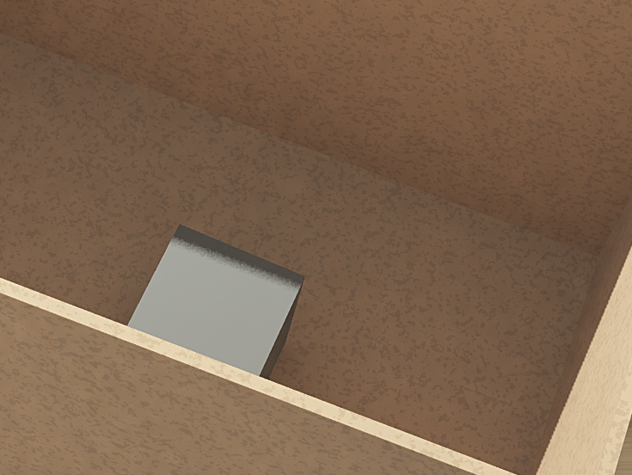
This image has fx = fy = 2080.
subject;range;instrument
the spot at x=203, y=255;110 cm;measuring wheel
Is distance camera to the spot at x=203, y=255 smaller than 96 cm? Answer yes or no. No
